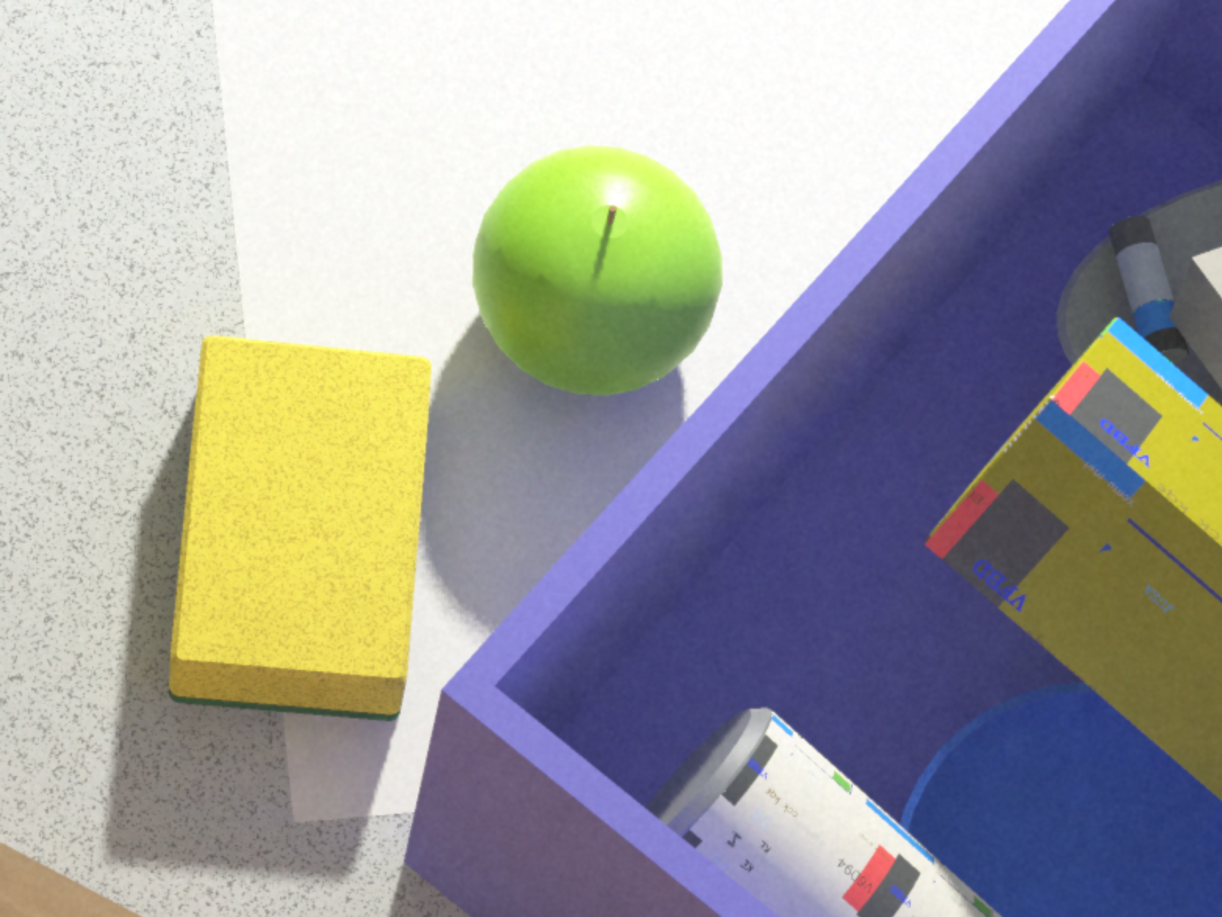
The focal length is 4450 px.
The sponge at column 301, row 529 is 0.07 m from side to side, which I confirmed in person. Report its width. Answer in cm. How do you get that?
Real size ~ 7.0 cm (as stated)
Answer: 7.0 cm
